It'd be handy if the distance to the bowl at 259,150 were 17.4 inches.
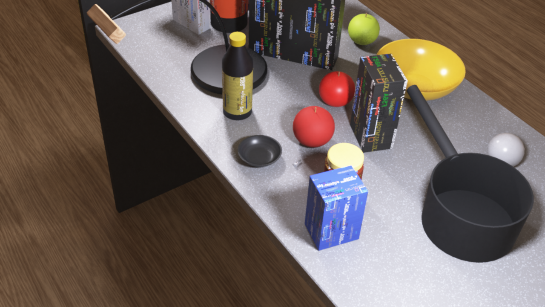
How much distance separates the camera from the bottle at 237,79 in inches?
52.2 inches
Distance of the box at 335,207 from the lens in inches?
43.4 inches
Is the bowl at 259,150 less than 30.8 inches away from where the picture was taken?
No
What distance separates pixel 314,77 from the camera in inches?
59.4 inches
